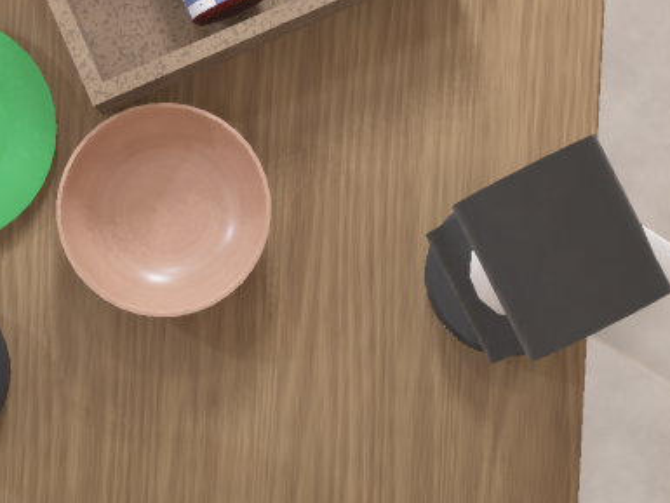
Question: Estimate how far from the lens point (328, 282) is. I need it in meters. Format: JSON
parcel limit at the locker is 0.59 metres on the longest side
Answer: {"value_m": 1.98}

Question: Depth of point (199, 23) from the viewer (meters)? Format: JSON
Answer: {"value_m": 1.95}

